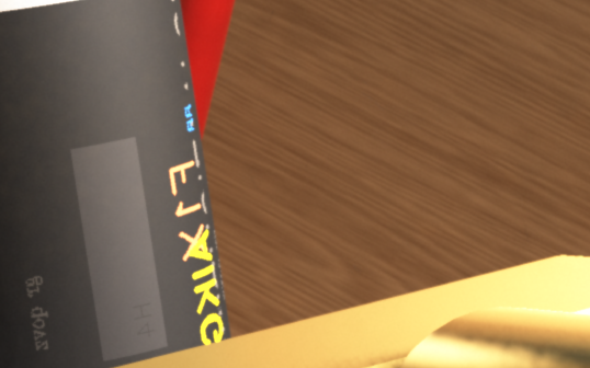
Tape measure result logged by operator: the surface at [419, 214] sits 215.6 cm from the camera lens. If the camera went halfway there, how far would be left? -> 107.8 cm
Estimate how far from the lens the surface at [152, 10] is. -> 58.9 cm
